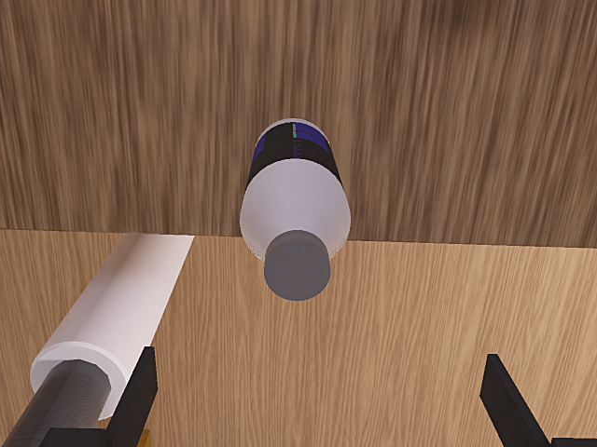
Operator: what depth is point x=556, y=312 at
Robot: The depth of point x=556, y=312 is 129.5 centimetres.
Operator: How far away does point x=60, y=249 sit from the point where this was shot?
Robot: The range from the camera to point x=60, y=249 is 120.2 centimetres.
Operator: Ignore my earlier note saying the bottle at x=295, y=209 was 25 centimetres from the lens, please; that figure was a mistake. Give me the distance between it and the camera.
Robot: Measured from the camera, the bottle at x=295, y=209 is 25.6 centimetres away.
